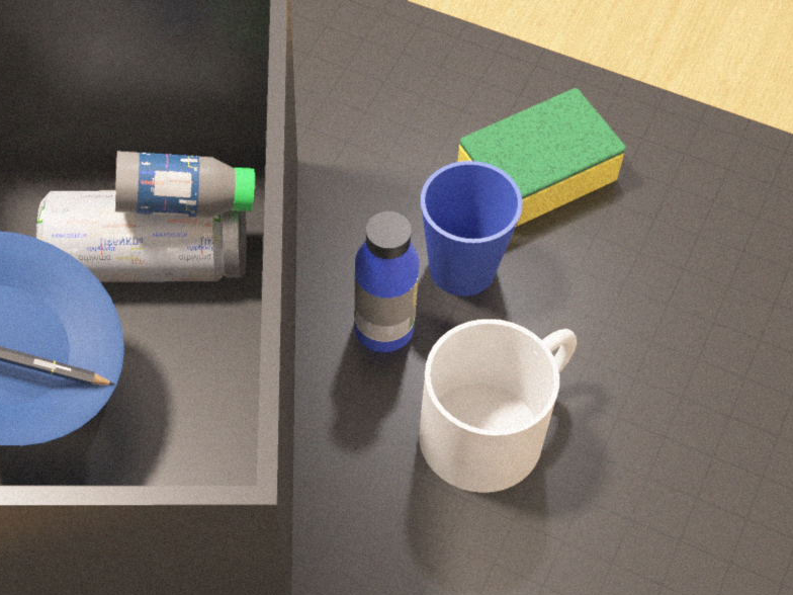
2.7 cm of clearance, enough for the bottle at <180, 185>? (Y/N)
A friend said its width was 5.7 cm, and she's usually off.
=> N.
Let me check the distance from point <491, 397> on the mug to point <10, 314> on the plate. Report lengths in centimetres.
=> 34 cm.
